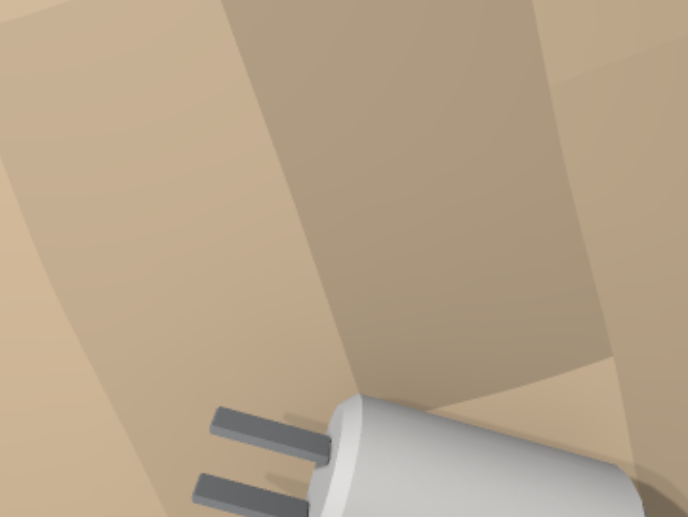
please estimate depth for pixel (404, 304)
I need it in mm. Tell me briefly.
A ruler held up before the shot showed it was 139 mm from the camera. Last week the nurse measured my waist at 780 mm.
In camera coordinates, pixel (404, 304) has a depth of 139 mm.

